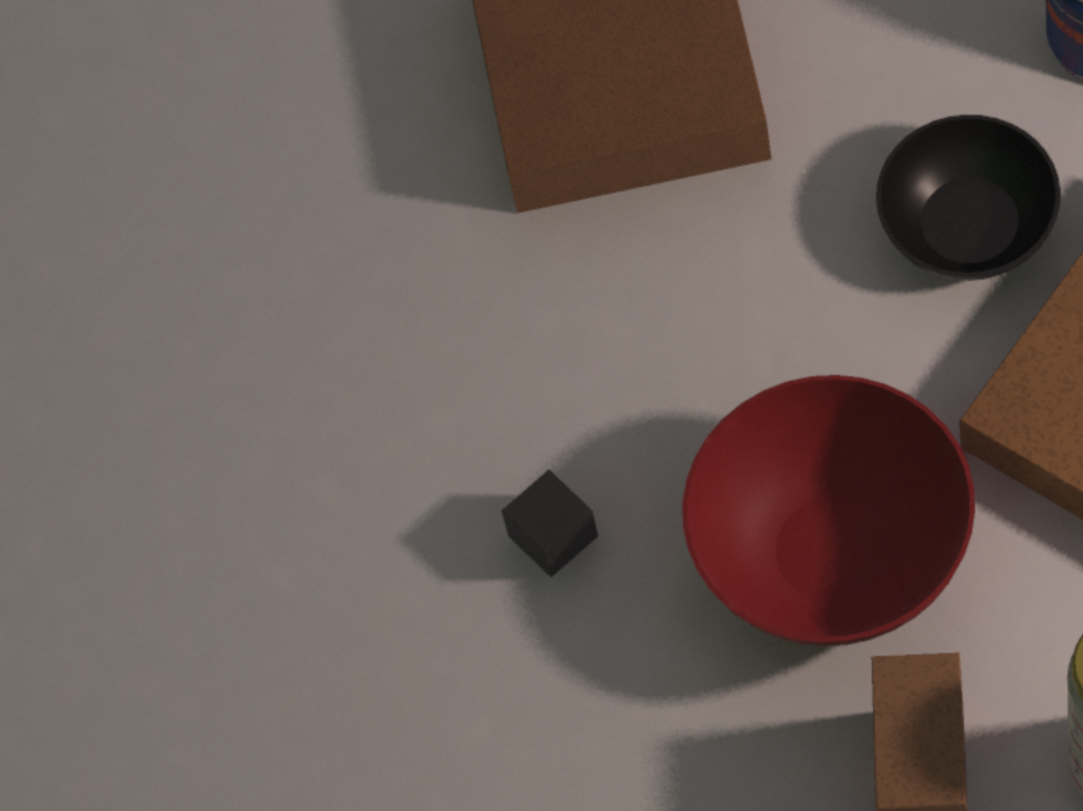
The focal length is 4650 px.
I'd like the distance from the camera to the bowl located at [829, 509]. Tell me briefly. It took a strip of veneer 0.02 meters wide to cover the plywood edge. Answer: Approximately 2.76 meters.
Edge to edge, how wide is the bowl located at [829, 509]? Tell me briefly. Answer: Approximately 0.16 meters.
